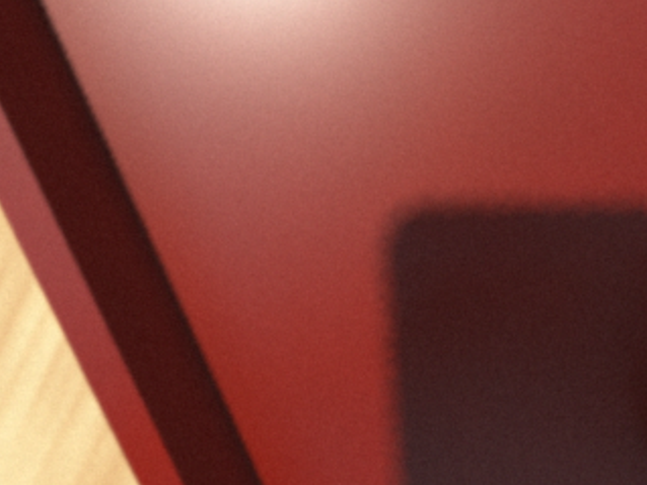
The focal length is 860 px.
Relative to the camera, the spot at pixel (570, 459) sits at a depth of 11 centimeters.
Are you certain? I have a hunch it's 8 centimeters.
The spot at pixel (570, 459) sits 11 centimeters from the camera.
